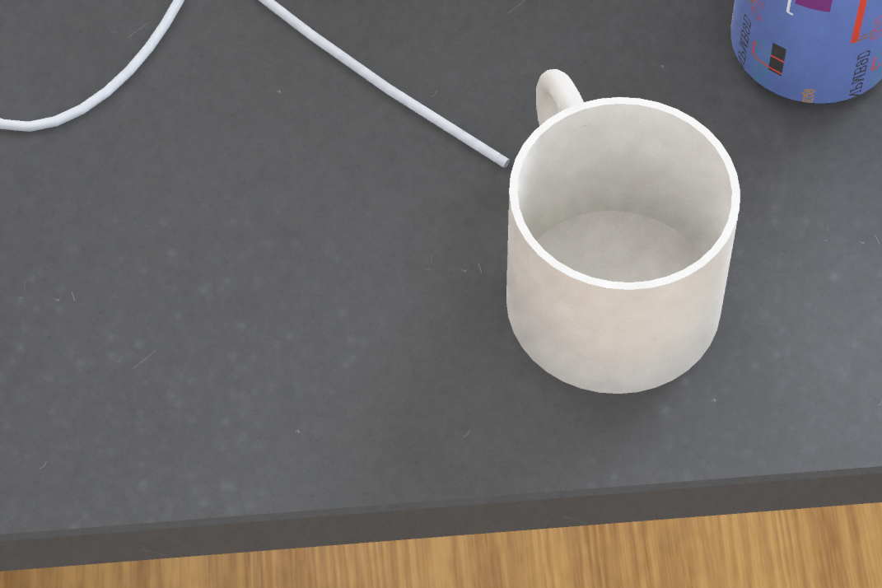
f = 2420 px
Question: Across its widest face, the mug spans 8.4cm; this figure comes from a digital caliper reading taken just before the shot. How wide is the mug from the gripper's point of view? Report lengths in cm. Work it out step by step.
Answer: Actual size = 8.4 cm, as given
So the width is 8.4 cm.
